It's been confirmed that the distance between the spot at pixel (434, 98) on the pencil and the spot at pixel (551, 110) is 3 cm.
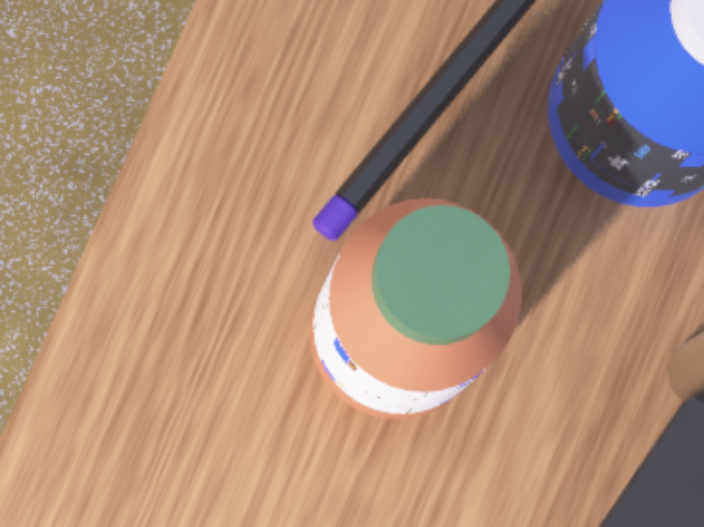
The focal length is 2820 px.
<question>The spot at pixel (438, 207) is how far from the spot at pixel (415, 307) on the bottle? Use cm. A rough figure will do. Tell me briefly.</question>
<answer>Straight line: 2 cm.</answer>
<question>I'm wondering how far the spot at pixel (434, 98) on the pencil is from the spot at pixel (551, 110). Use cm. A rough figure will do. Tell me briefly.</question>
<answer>3 cm, as you mentioned.</answer>
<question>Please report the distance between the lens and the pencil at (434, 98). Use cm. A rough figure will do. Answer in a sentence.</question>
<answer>That's 70 cm.</answer>
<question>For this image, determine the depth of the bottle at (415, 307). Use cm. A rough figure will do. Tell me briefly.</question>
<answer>Depth: 60 cm.</answer>
